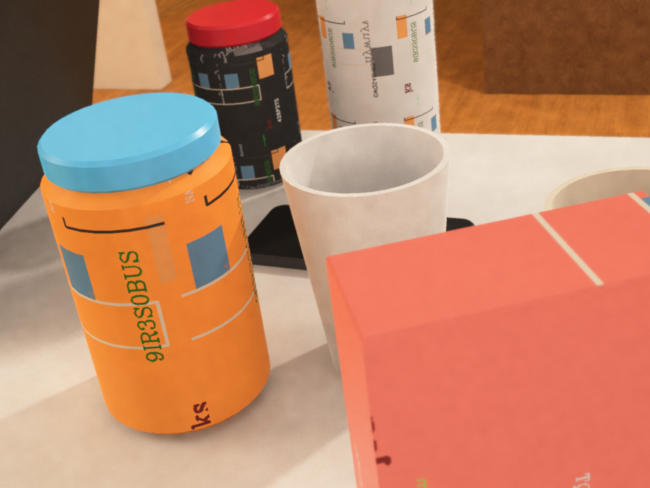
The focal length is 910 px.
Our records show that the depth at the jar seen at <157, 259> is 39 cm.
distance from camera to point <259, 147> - 65 cm
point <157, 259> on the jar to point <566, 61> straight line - 244 cm
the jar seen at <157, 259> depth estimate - 39 cm
